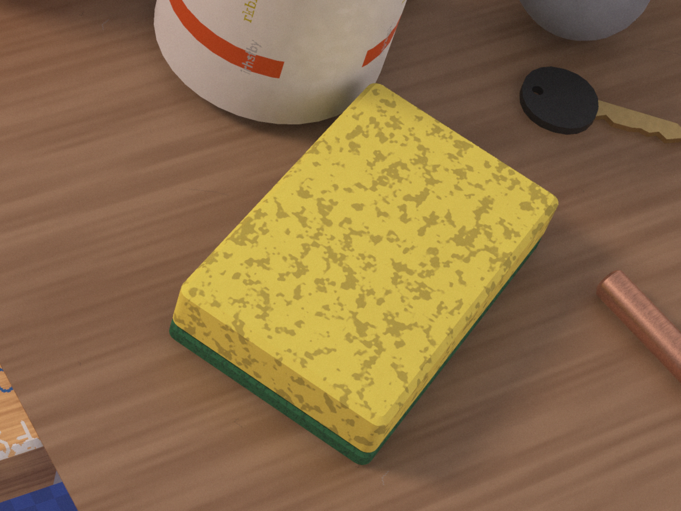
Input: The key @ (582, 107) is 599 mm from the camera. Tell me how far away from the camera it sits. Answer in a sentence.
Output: The key @ (582, 107) has a depth from the camera of 599 mm.
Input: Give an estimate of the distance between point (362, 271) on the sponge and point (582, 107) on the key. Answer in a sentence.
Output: The direct distance between point (362, 271) on the sponge and point (582, 107) on the key works out to 114 mm.
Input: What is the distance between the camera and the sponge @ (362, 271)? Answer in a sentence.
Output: The camera sees the sponge @ (362, 271) at a depth of 520 mm.
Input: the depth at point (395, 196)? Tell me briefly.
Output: The range from the camera to point (395, 196) is 537 mm.
